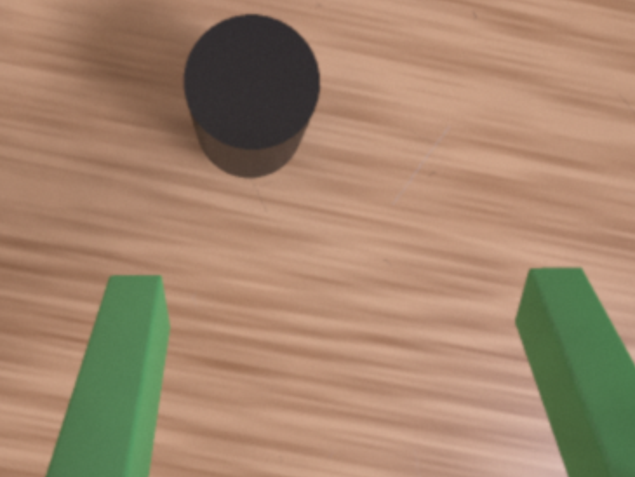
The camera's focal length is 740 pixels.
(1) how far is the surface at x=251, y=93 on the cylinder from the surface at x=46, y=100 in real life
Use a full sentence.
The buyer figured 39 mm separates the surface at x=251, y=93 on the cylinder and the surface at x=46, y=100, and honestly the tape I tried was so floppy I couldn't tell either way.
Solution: Going straight from the surface at x=251, y=93 on the cylinder to the surface at x=46, y=100 covers 79 mm.
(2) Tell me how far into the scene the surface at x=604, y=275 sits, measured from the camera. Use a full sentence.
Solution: Seen from the camera, the surface at x=604, y=275 lies at a depth of 234 mm.
